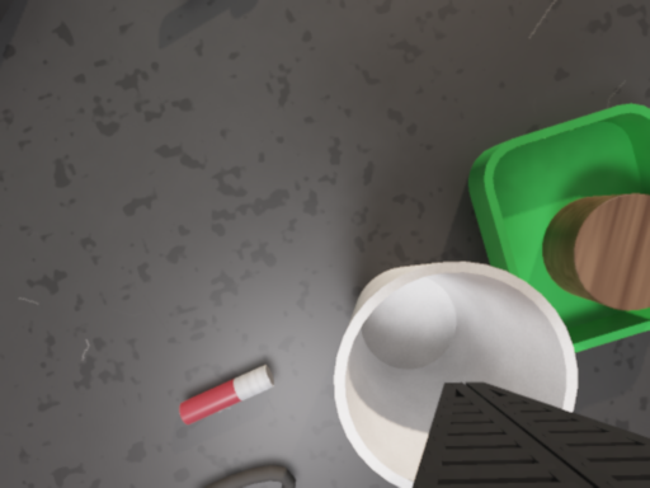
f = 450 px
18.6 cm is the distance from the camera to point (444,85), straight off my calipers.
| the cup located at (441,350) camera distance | 19 cm |
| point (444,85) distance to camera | 18.6 cm |
